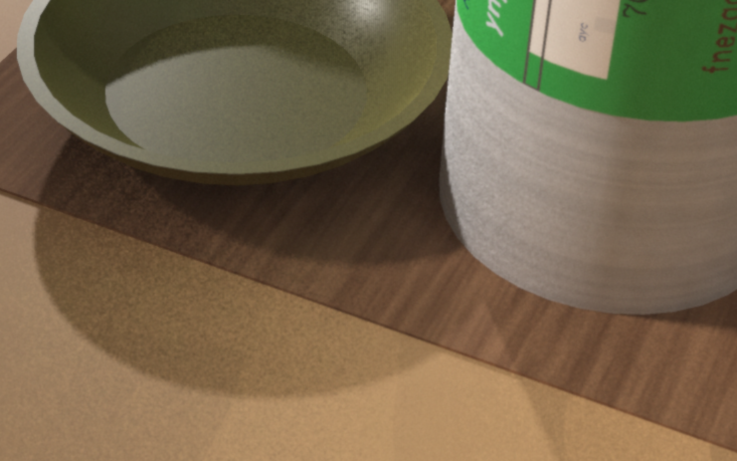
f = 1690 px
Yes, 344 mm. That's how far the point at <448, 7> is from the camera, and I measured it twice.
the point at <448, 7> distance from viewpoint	344 mm.
